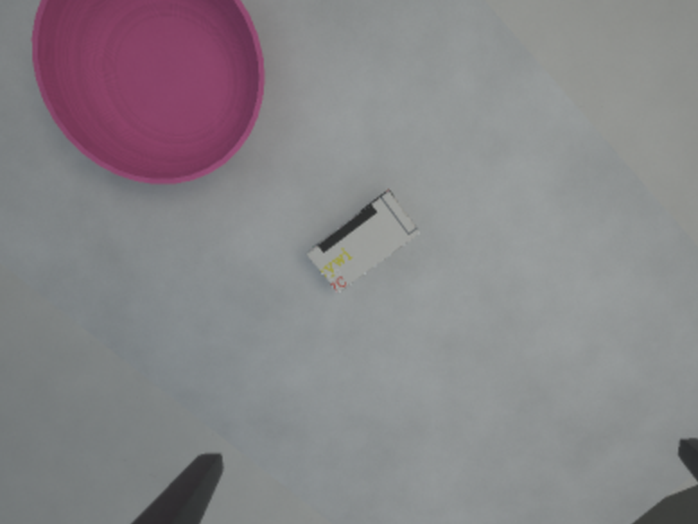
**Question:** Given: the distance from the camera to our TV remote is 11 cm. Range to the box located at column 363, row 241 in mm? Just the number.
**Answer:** 307

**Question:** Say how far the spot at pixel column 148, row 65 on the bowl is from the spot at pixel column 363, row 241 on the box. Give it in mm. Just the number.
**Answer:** 162

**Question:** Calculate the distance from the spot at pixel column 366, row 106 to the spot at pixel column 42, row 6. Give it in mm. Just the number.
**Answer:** 174

